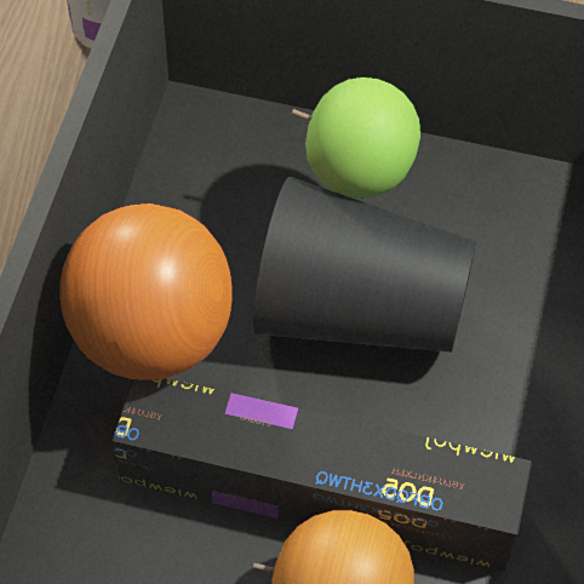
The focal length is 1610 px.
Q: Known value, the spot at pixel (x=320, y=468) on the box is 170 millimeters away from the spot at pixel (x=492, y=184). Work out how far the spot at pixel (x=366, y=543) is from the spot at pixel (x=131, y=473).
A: about 104 millimeters
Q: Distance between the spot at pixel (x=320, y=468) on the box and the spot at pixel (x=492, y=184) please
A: 170 millimeters
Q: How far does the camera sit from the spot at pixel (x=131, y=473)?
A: about 599 millimeters
